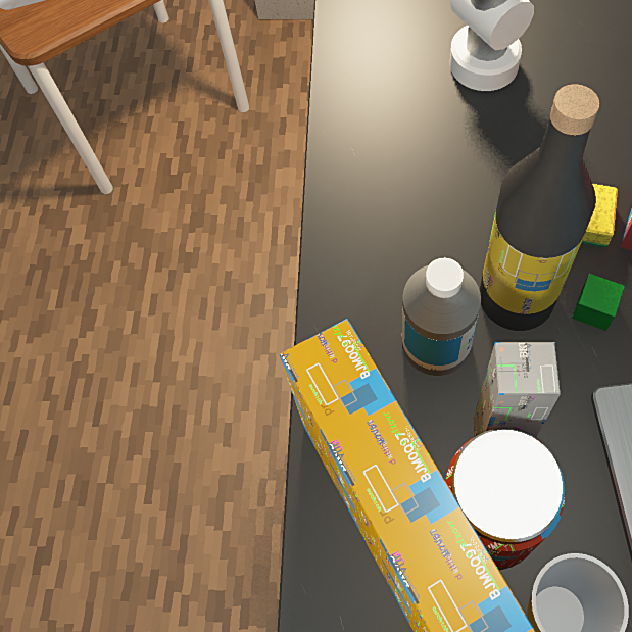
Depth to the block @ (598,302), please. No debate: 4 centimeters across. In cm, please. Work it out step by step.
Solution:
Real size ≈ 4.0 cm (given)
Edges: (580, 296), (617, 309)
Size in the image = √((617 - 580)² + (309 - 296)²) = 39 px
Focal length ≈ 800 px
Distance from the camera = focal length · real size / size in the image = 800 · 4.0 / 39 = 82.1 cm
